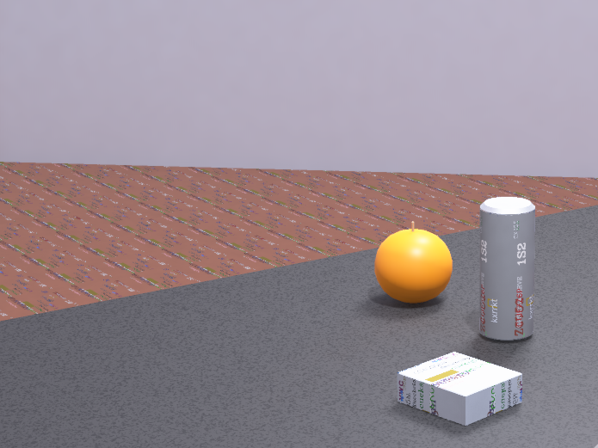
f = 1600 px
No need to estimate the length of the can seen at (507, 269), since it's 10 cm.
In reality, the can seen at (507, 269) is 4 cm wide.
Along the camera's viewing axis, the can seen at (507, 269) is 109 cm out.
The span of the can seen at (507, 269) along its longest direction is 10 cm.
